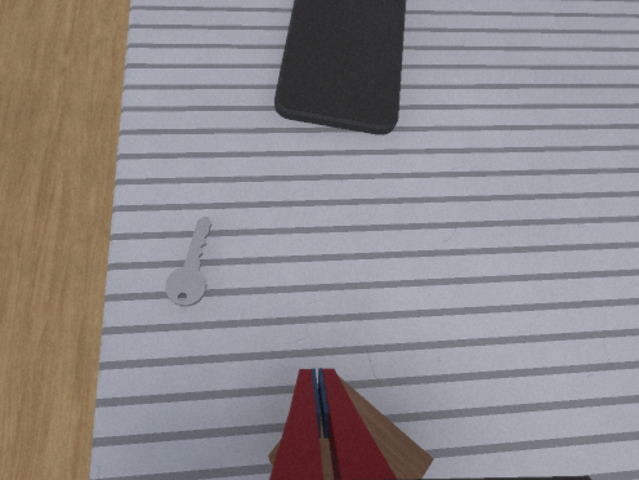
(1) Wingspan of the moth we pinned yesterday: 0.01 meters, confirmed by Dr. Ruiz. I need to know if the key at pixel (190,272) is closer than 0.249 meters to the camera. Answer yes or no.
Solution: yes
